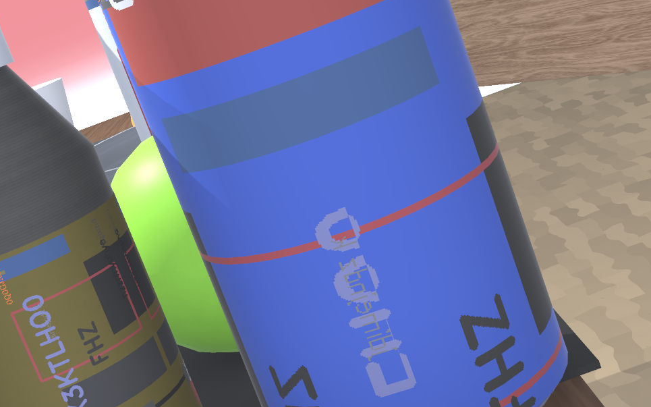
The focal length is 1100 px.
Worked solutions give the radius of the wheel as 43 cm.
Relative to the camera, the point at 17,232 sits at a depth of 23 cm.
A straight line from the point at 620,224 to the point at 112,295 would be 263 cm long.
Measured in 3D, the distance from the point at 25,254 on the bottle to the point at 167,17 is 6 cm.
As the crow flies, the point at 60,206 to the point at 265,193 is 5 cm.
